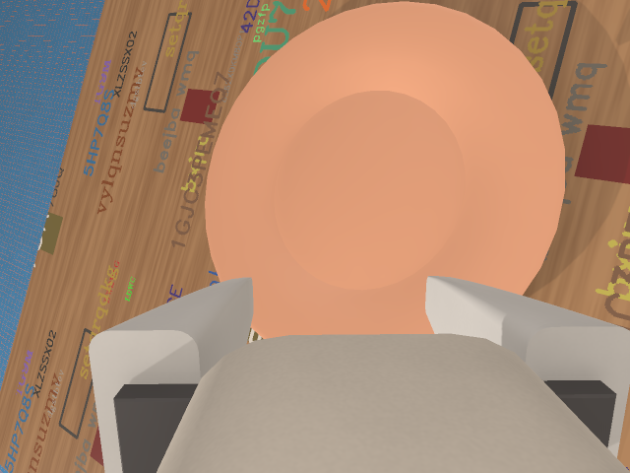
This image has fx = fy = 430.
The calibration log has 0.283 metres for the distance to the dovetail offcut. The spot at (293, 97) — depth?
It's about 0.271 metres away.
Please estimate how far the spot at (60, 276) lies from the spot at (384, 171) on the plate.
roughly 0.302 metres
